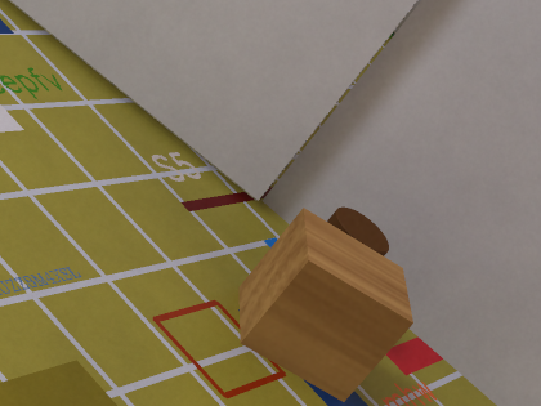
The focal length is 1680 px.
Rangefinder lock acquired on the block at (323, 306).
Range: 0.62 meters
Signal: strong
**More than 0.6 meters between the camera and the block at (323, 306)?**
Yes.

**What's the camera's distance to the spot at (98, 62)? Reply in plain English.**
0.729 meters.

